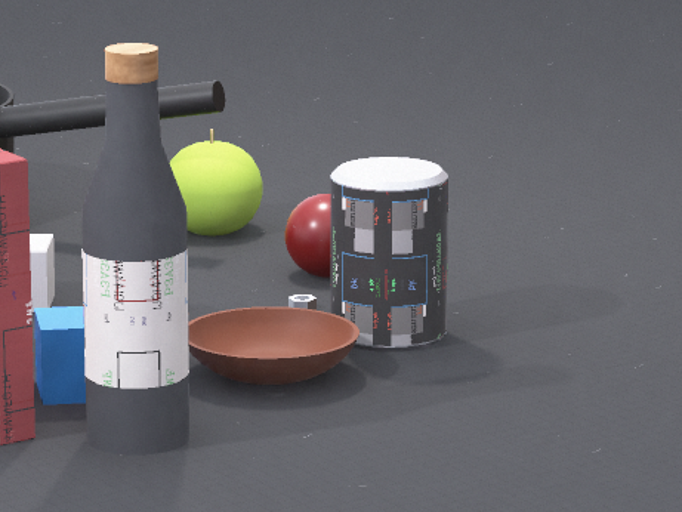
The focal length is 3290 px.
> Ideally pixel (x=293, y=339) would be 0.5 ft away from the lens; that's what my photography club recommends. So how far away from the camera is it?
6.8 ft
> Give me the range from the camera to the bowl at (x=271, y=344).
6.8 ft
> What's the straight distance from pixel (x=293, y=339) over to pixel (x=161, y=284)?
0.7 ft
